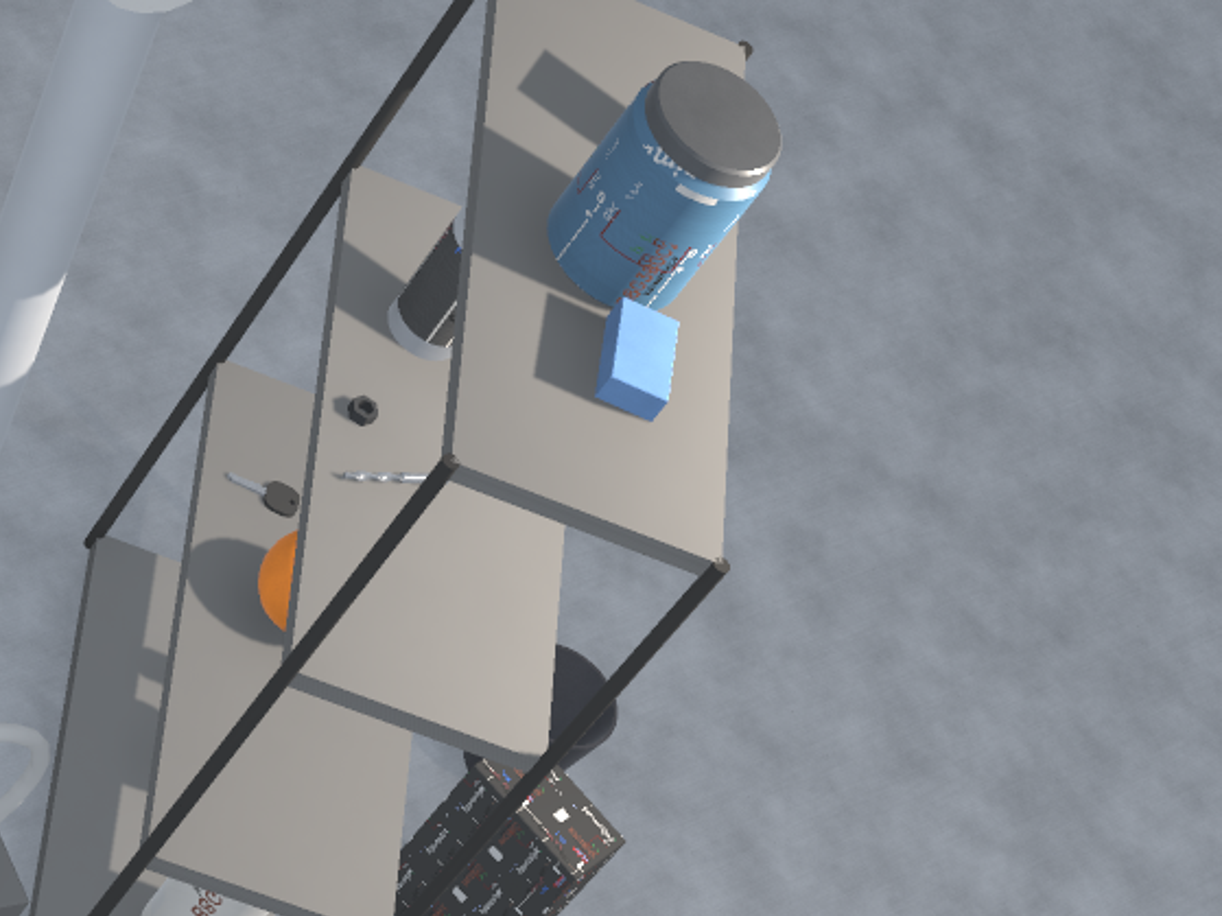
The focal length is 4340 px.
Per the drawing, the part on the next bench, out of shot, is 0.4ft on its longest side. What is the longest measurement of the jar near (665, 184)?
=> approximately 0.5ft
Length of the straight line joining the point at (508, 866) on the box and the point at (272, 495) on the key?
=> approximately 1ft
